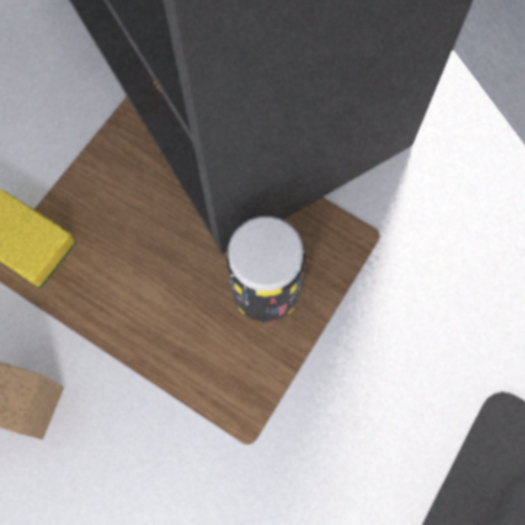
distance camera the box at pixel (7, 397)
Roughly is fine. 28 inches
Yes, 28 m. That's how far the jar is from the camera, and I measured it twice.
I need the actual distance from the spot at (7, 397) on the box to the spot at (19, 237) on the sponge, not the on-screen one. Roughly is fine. 7 inches
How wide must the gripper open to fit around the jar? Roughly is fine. 3 inches
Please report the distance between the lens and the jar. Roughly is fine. That 28 m doesn't fit this picture. I'd estimate 28 inches.
